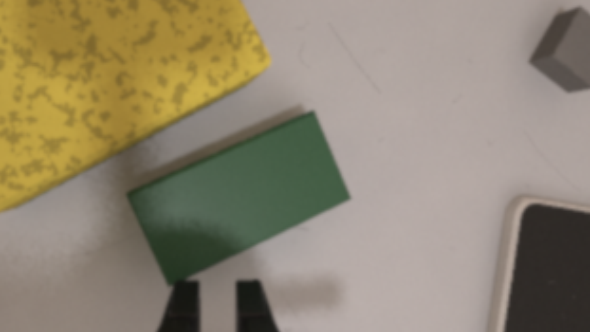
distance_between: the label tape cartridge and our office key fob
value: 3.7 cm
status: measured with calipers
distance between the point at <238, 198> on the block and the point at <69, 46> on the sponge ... 8 cm
